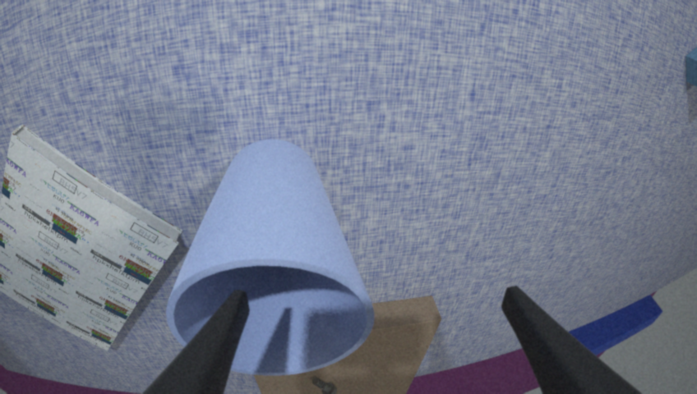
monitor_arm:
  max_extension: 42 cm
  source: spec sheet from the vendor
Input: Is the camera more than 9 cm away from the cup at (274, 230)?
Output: yes
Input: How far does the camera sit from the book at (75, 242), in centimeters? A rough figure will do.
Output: 20 cm
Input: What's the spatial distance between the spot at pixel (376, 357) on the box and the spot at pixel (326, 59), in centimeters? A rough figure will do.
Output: 27 cm
